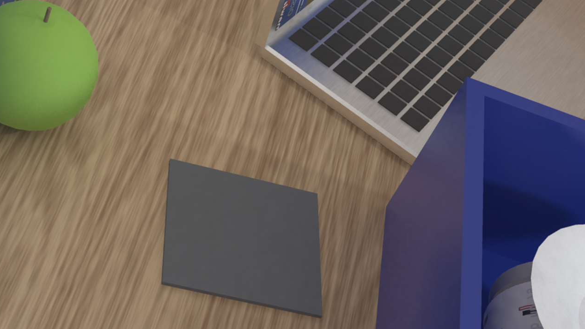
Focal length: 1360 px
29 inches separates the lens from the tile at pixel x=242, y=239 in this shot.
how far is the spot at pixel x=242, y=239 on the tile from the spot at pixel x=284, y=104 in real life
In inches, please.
4.7 inches

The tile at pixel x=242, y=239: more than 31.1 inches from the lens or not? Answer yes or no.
No

